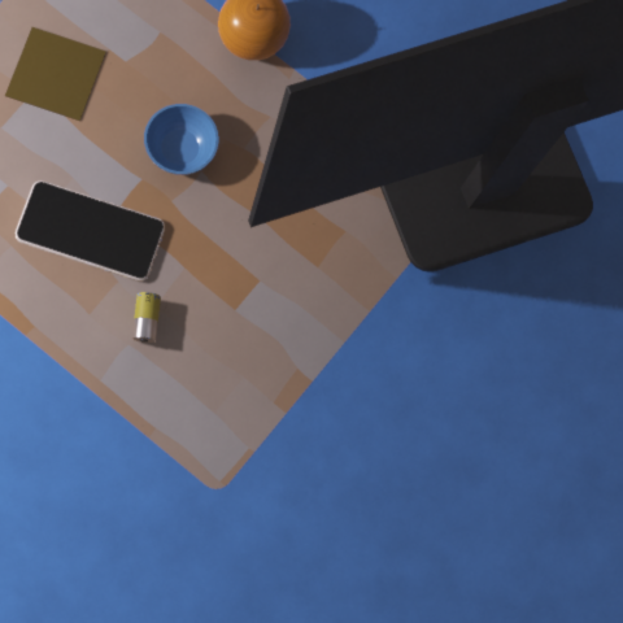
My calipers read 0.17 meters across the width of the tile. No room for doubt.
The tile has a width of 0.17 meters.
